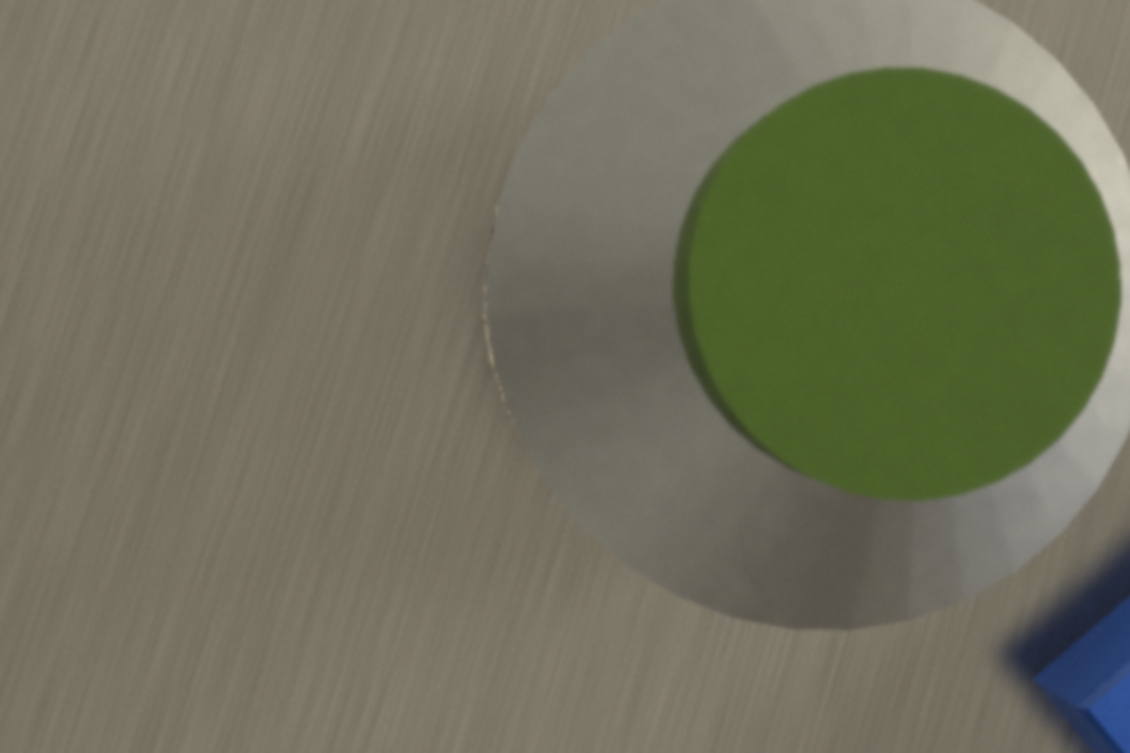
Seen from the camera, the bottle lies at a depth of 6.3 inches.
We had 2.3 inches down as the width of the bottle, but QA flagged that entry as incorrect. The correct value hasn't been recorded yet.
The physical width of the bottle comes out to 2.2 inches.
